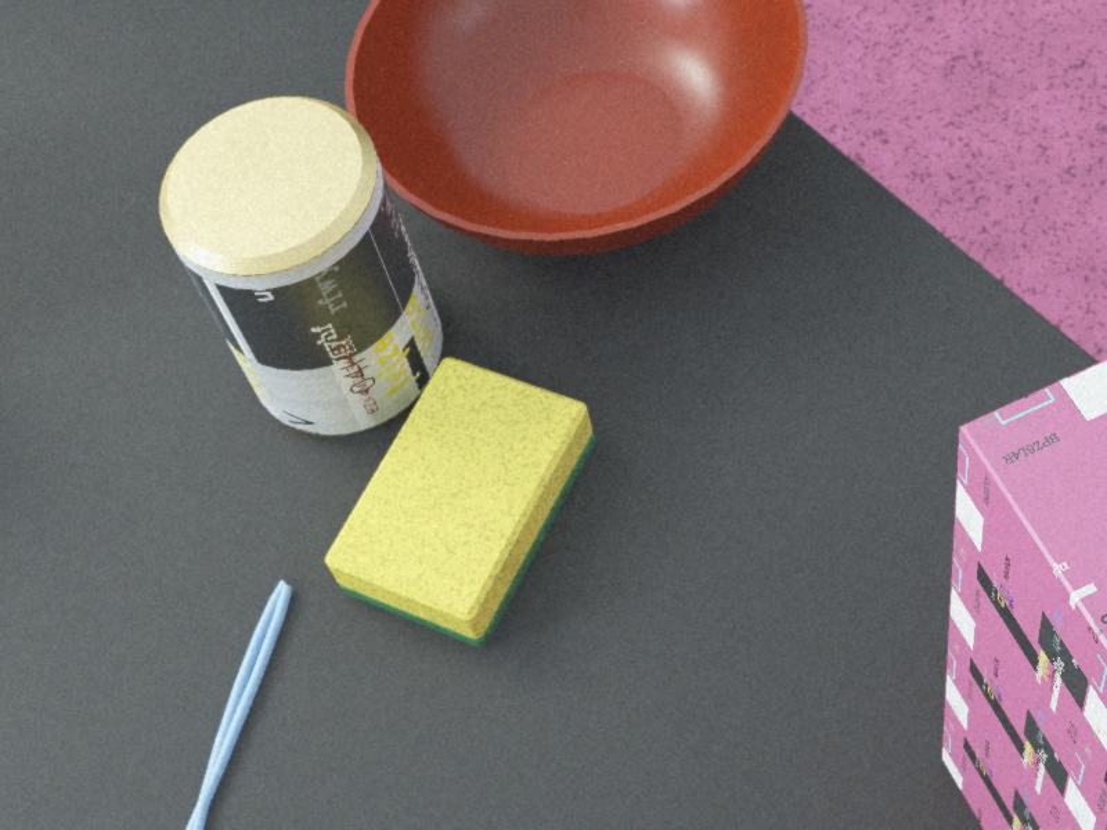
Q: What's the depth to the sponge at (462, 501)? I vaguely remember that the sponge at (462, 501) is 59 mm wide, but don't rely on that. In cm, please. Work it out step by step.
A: Actual span ≈ 6.1 cm
Endpoints: (386, 456), (541, 539)
Span in pixels = √((541 - 386)² + (539 - 456)²) = 176 px
Focal length ≈ 1840 px
Distance = focal length × actual span / span in pixels = 1840 × 6.1 / 176 = 63.8 cm
